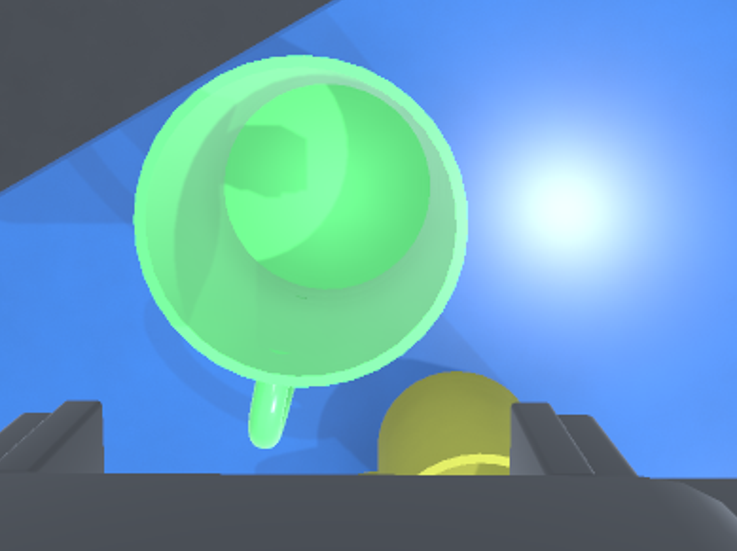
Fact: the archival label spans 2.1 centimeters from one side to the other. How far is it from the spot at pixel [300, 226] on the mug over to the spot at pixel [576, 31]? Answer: ~13.4 centimeters
